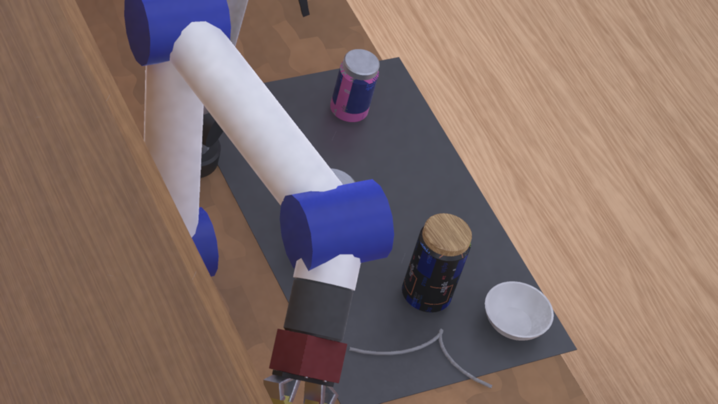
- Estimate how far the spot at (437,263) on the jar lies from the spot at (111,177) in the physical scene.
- 0.64 metres
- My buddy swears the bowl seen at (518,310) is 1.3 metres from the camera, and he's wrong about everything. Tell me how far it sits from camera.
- 2.78 metres
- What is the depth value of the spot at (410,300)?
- 2.74 metres
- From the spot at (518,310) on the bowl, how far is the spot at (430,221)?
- 0.22 metres
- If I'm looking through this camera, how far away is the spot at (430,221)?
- 2.67 metres
